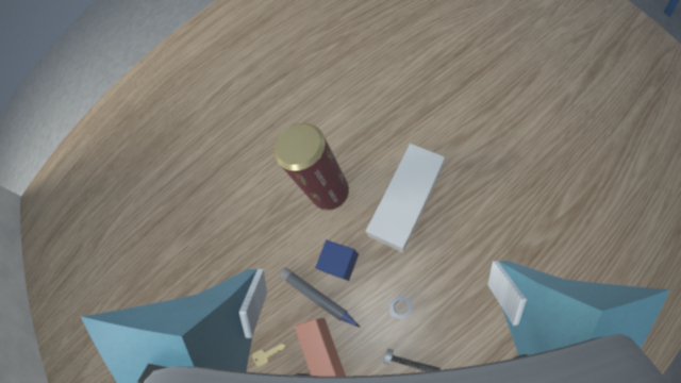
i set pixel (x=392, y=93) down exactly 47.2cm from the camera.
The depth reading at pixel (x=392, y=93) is 47.2cm.
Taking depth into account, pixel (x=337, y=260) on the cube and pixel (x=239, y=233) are 16cm apart.
